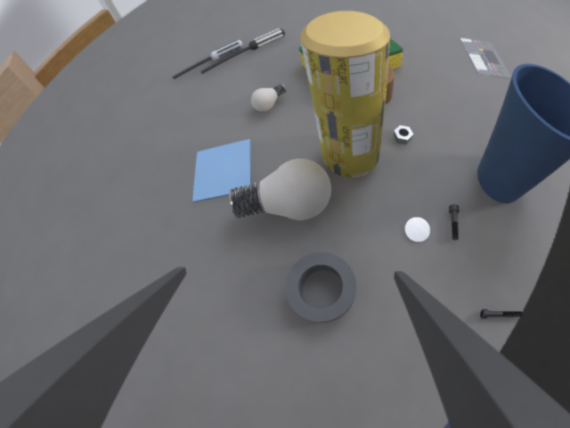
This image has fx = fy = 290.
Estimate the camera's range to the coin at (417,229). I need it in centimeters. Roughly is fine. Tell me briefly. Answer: 21 centimetres or so.
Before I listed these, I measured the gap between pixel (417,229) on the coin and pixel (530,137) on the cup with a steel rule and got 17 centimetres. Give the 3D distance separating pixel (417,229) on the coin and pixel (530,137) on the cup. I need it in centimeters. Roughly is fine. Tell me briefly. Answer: Straight line: 17 centimetres.
